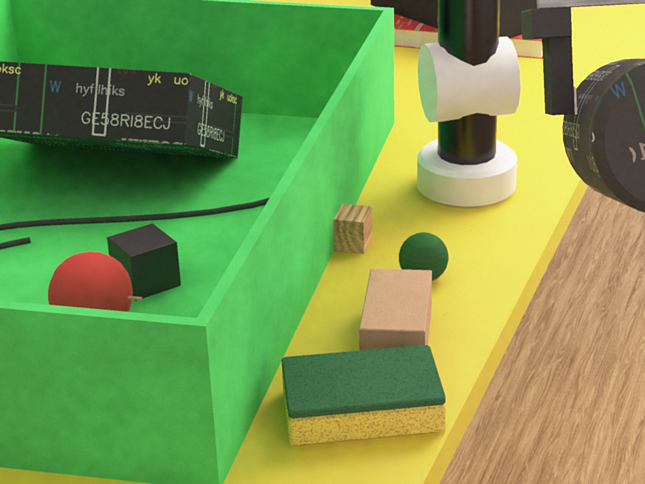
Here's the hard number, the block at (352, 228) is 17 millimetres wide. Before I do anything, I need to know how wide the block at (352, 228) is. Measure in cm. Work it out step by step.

Physical size = 1.7 cm, as given
No estimate is needed, so the answer is 1.7 cm.
